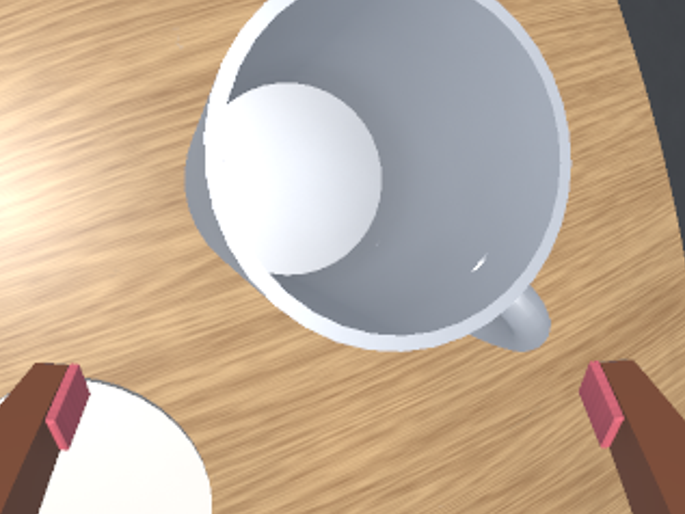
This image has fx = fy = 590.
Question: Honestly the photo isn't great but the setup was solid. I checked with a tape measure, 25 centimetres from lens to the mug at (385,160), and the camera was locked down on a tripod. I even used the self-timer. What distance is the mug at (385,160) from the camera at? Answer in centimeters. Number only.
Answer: 25

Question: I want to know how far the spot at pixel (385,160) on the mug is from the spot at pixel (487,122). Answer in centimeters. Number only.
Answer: 9

